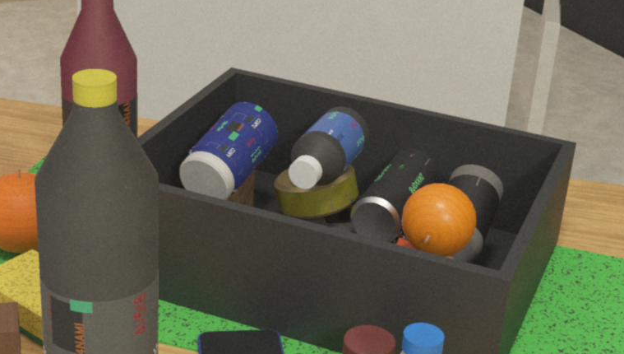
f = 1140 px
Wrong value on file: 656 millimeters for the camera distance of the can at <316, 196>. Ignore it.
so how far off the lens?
1147 millimeters.
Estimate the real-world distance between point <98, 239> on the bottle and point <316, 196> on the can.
387 millimeters.
